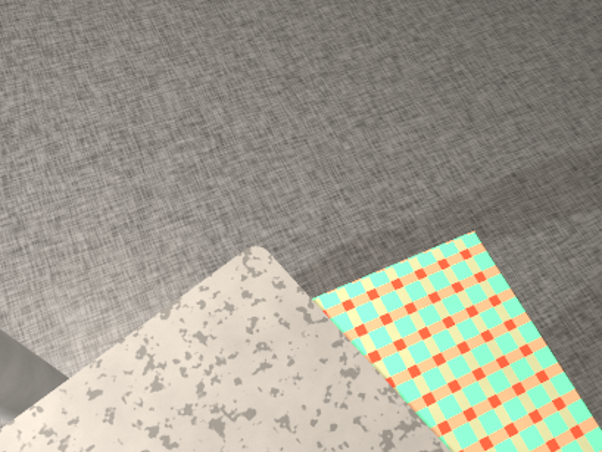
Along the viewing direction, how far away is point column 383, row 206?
138.8 centimeters.
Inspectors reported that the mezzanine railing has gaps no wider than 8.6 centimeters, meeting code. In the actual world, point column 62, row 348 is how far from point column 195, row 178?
48.6 centimeters.
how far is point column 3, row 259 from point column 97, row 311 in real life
24.8 centimeters.
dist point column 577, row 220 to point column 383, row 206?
50.1 centimeters.
